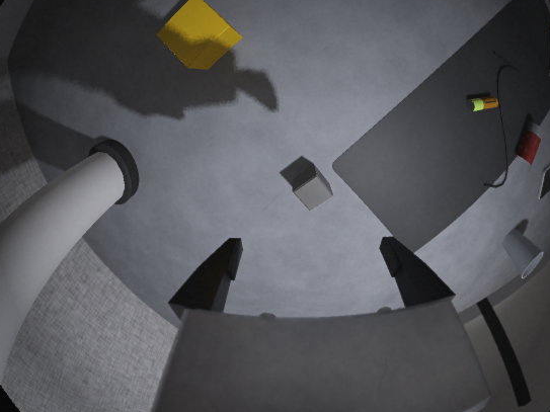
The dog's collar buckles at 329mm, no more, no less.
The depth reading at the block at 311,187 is 198mm.
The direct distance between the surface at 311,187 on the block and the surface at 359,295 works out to 254mm.
